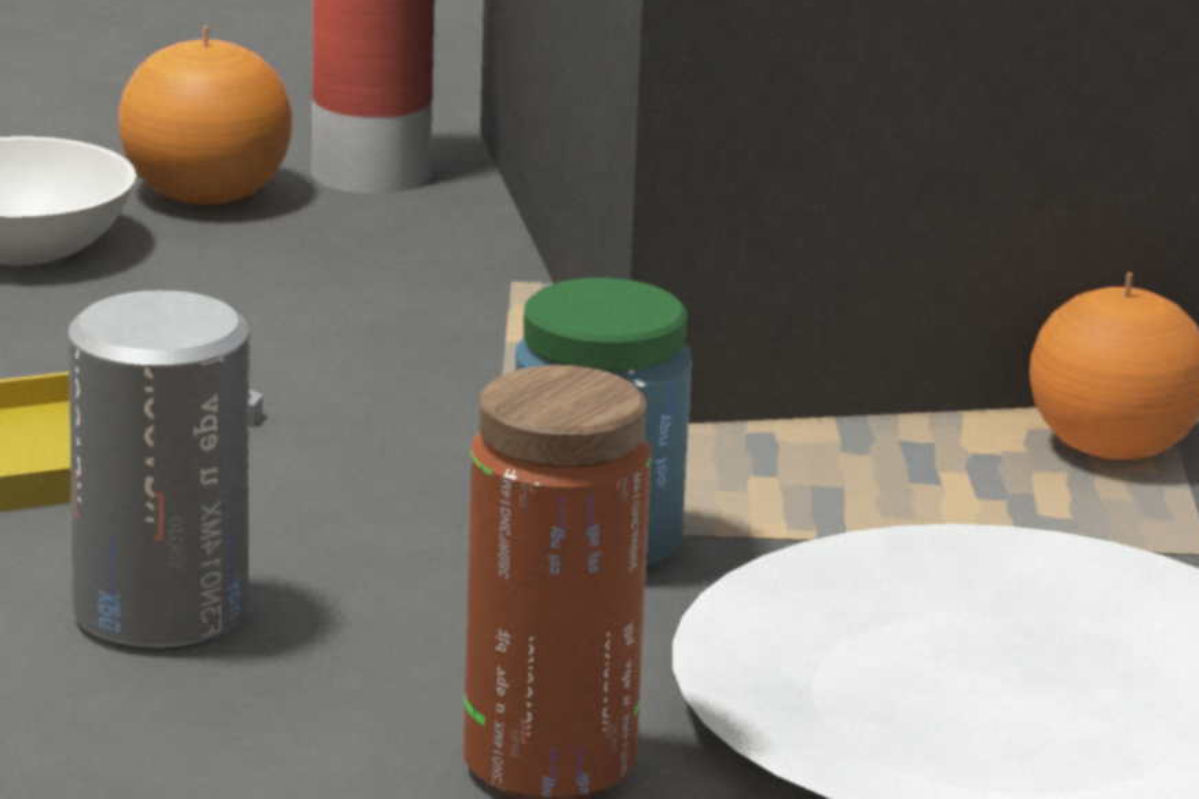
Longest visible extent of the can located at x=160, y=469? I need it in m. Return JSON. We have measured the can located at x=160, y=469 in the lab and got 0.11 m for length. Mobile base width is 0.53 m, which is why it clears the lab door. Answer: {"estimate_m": 0.11}
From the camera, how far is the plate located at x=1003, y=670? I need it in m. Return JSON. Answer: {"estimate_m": 1.16}
